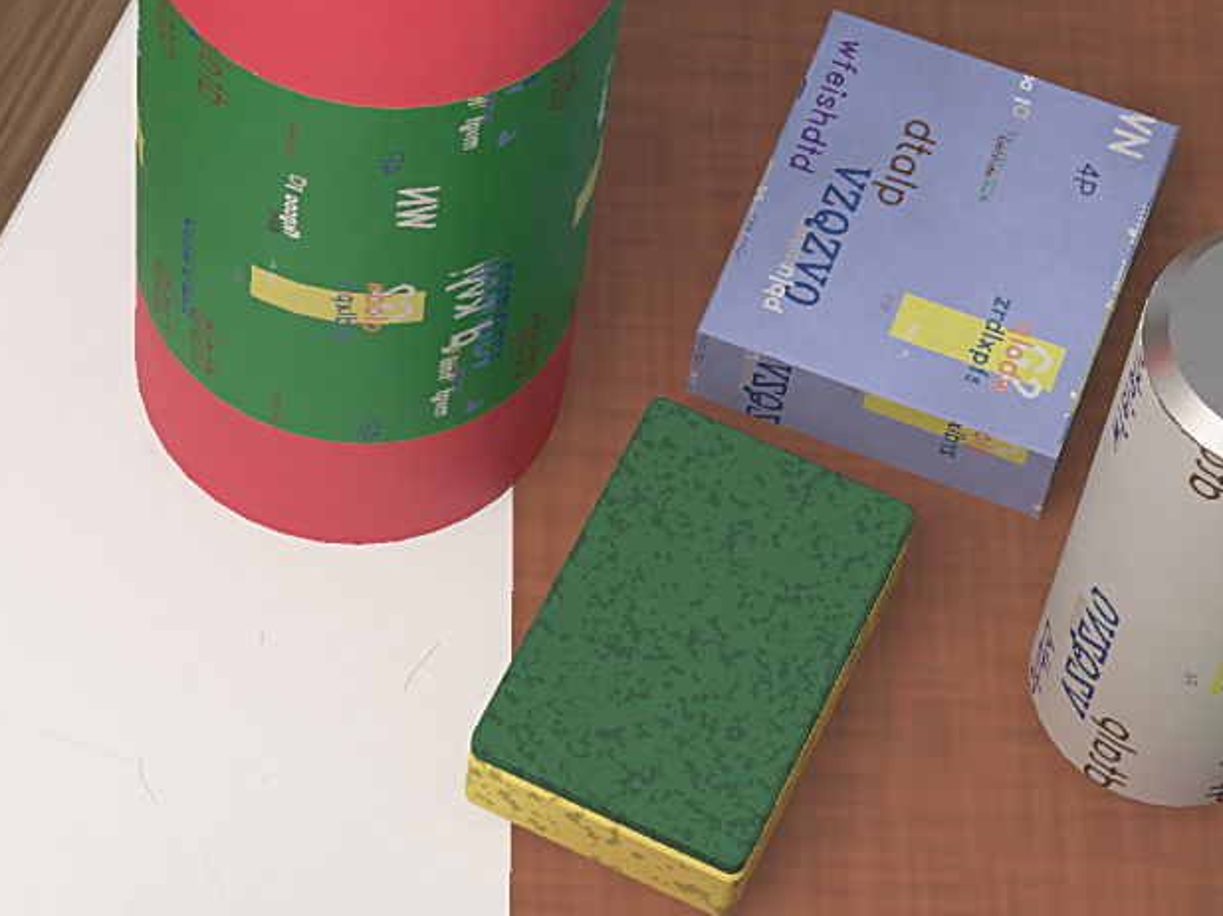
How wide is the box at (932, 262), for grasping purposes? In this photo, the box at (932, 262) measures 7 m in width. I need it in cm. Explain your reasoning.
7 m can't be right, so I'll go by the picture.
Depth ≈ 100.0 cm
Endpoints: (756, 196), (1109, 322)
Apparent size = √((1109 - 756)² + (322 - 196)²) = 375 px
Focal length ≈ 4990 px
Actual size = depth · apparent size / focal length = 100.0 · 375 / 4990 = 7.5 cm
